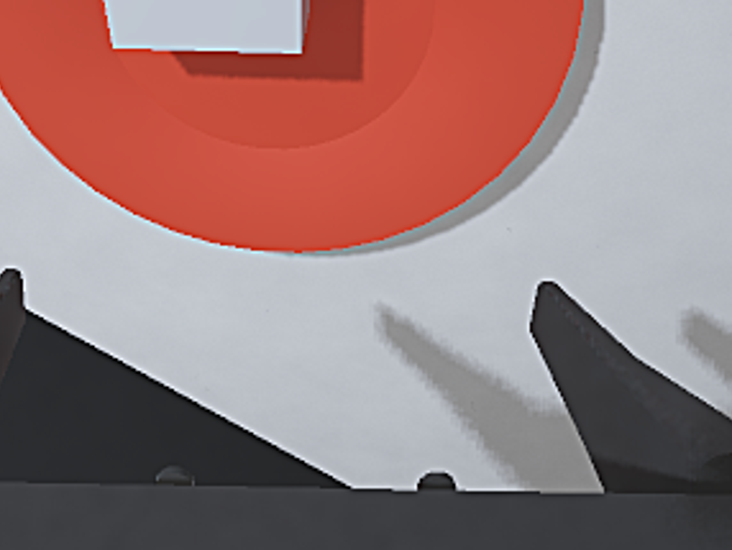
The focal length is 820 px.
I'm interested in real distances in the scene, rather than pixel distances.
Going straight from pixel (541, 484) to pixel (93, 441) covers 0.431 m.
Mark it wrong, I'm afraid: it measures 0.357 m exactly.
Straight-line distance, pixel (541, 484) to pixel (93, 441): 0.357 m.
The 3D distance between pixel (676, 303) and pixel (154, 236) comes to 0.168 m.
